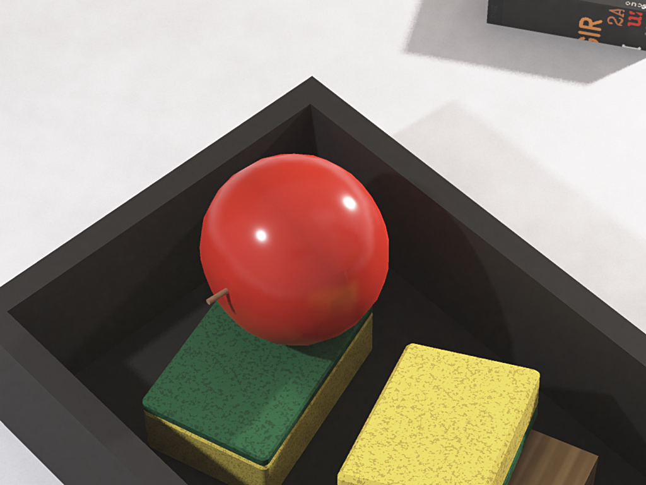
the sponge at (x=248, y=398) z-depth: 0.855m
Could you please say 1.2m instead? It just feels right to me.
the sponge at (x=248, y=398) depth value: 0.855m
